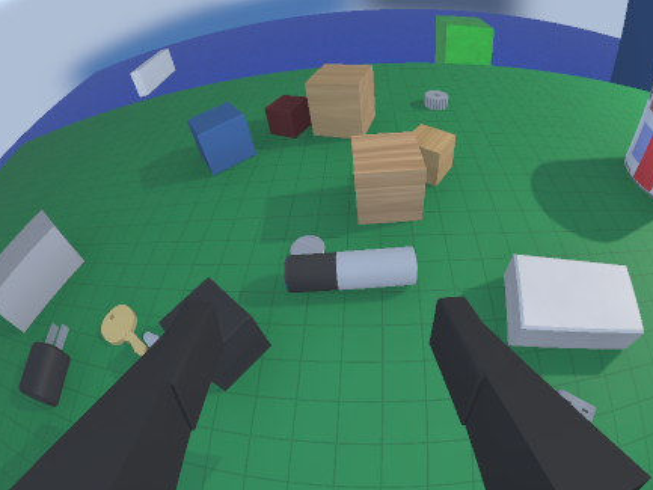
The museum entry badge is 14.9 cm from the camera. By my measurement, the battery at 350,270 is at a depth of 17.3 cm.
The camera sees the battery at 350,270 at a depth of 17.3 cm.
